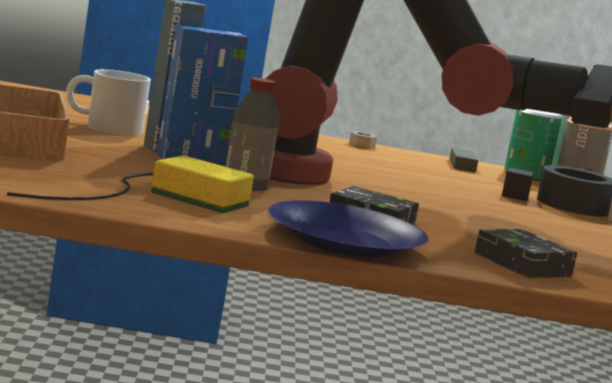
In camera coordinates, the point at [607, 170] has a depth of 17 feet.
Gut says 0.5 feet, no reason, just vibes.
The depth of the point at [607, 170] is 17 feet.
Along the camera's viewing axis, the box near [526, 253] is 4 feet out.
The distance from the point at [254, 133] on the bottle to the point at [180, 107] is 0.5 feet.
